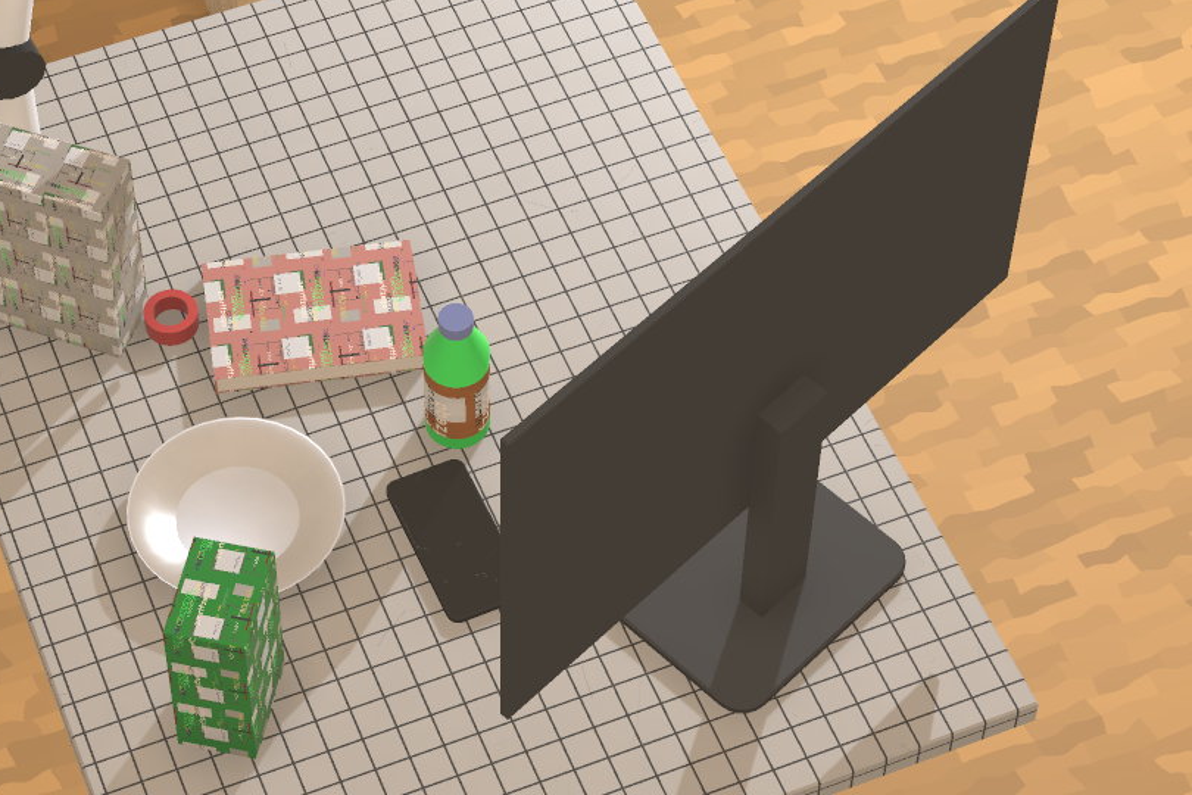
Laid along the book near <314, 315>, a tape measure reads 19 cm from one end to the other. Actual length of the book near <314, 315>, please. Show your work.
True span = 19.0 cm, as given
No estimate is needed, so the answer is 19.0 cm.
